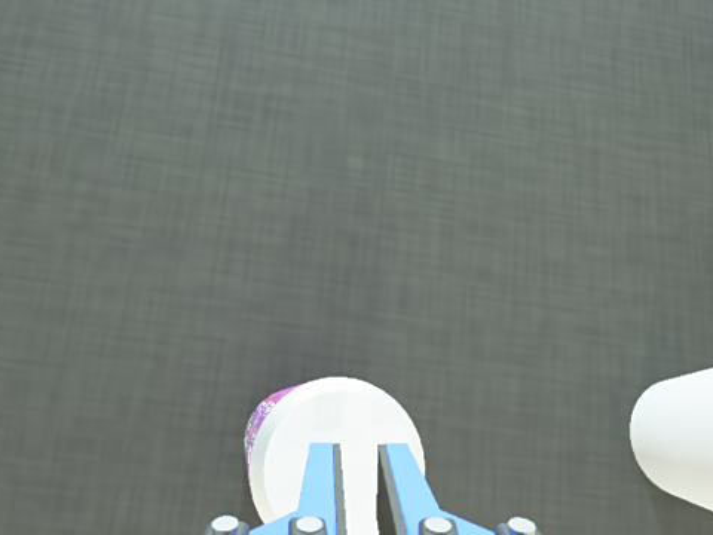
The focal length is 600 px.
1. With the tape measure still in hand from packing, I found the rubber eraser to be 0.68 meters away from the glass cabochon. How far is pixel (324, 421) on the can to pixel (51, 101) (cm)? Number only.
24.9
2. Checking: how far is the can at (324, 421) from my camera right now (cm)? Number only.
17.8
